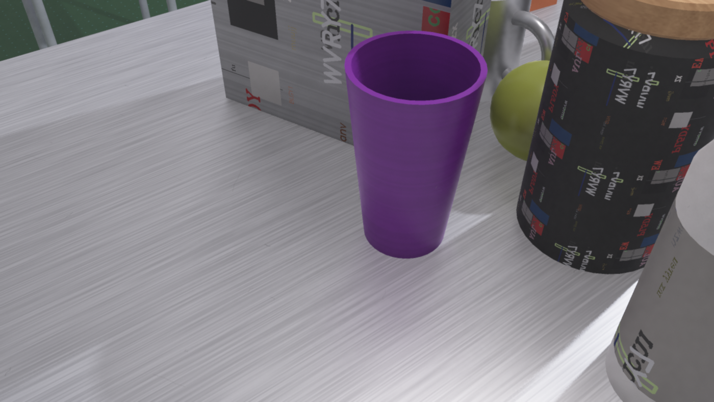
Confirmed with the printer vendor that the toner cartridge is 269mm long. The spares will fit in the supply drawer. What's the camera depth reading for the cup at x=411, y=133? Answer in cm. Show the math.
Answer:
True size ≈ 5.5 cm
Opposite edges: (352, 128), (464, 158)
Size in pixels = √((464 - 352)² + (158 - 128)²) = 116 px
Focal length ≈ 650 px
Distance from the camera = focal length × true size / size in pixels = 650 × 5.5 / 116 = 30.8 cm
